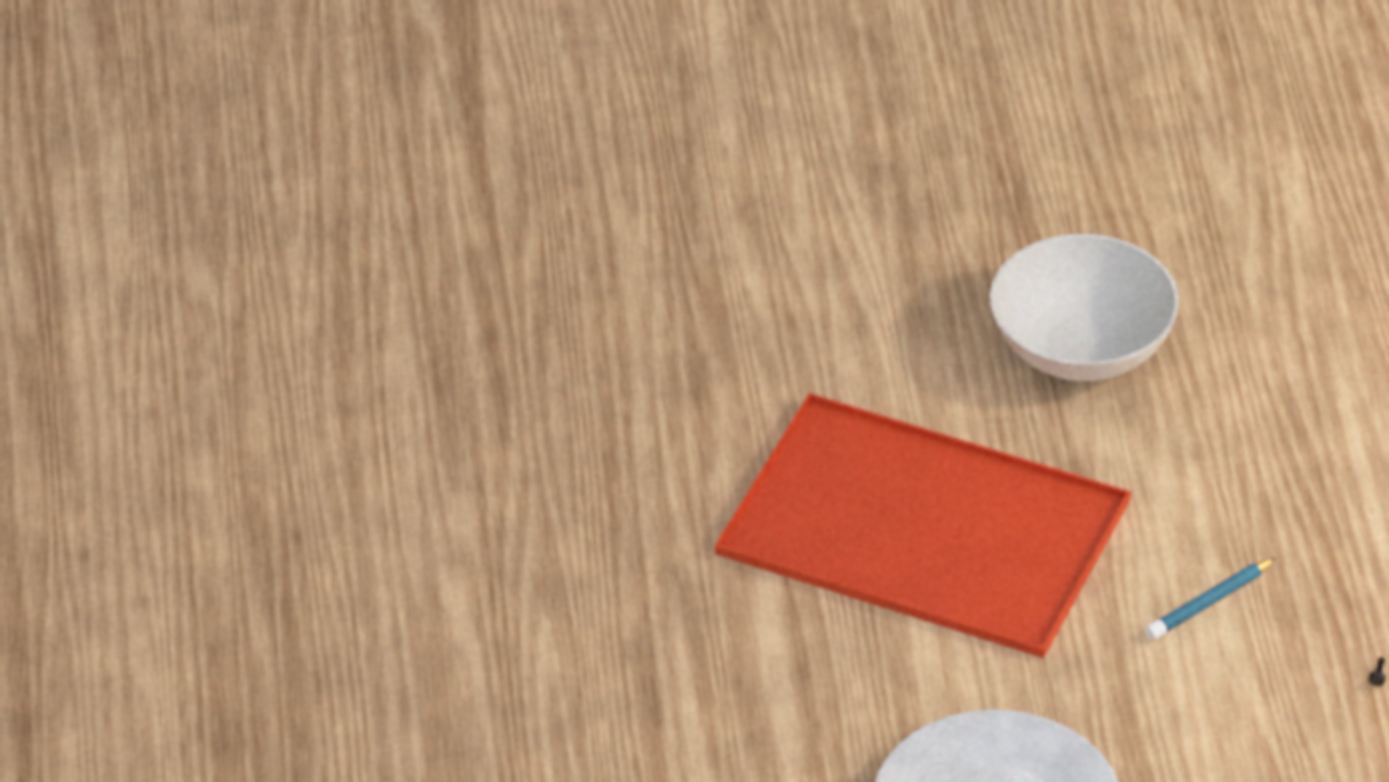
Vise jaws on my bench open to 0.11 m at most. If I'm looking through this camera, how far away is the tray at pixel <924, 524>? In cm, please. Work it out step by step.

Actual size: about 30.3 cm
Endpoints: (761, 471), (1088, 575)
Size in pixels = sqrt((1088 - 761)^2 + (575 - 471)^2) = 343 px
Focal length: about 5380 px
Distance = focal length * actual size / size in pixels = 5380 * 30.3 / 343 = 475.3 cm
